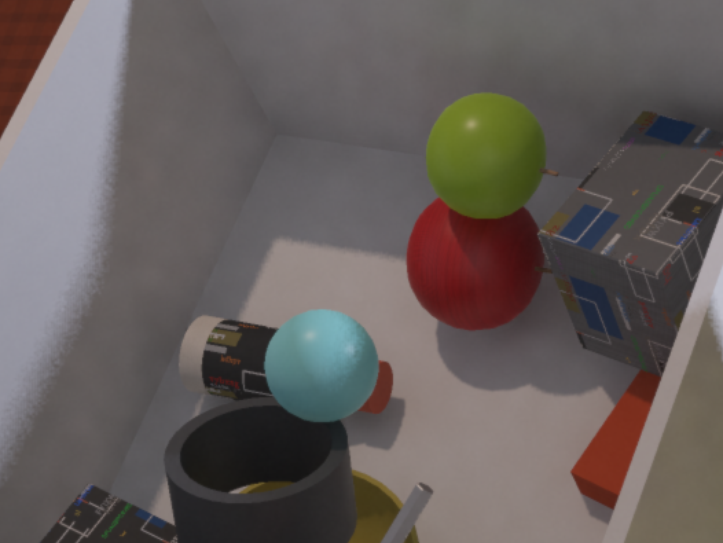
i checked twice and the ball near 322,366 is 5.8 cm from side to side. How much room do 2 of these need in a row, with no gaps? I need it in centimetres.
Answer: 11.6
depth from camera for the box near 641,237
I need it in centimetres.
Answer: 129.3
